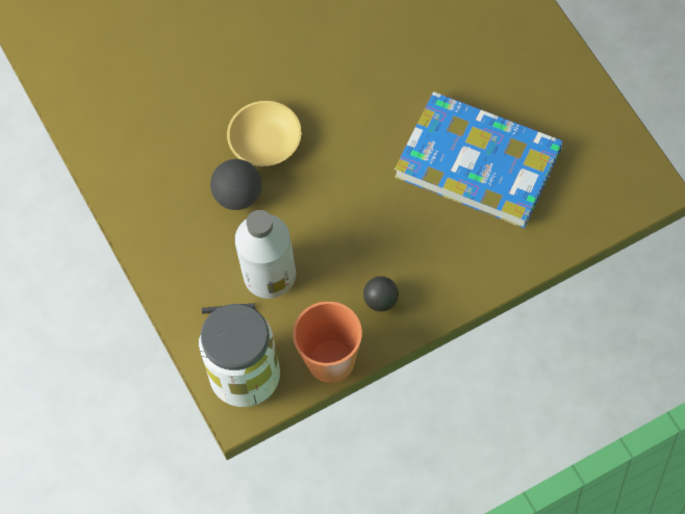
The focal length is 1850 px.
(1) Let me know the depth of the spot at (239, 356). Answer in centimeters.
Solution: 209 centimeters
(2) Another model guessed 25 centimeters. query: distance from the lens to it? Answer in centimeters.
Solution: 209 centimeters
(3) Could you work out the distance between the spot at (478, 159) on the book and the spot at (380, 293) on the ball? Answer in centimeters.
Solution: 22 centimeters
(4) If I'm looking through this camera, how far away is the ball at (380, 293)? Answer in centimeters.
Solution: 221 centimeters
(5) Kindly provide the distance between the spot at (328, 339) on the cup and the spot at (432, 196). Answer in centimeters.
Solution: 23 centimeters
